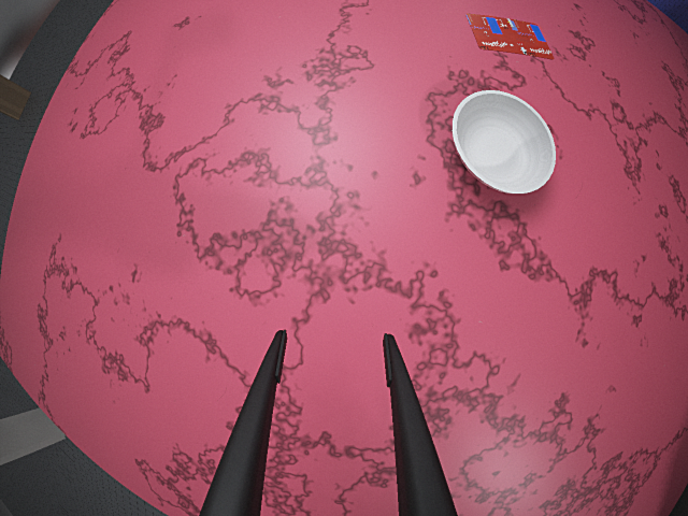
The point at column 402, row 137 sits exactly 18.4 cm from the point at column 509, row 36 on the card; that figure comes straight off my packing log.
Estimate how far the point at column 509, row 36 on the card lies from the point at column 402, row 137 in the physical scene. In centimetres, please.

The distance from the point at column 509, row 36 on the card to the point at column 402, row 137 is 18.4 cm.

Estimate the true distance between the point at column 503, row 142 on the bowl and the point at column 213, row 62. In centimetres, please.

The direct distance between the point at column 503, row 142 on the bowl and the point at column 213, row 62 works out to 29.3 cm.

